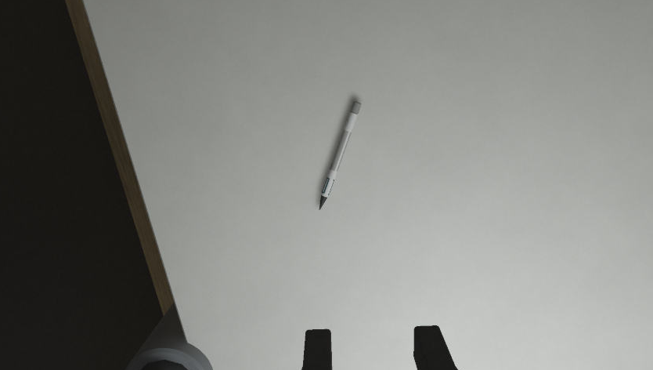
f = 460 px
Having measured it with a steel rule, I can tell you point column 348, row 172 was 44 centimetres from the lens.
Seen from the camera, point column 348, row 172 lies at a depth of 44 centimetres.
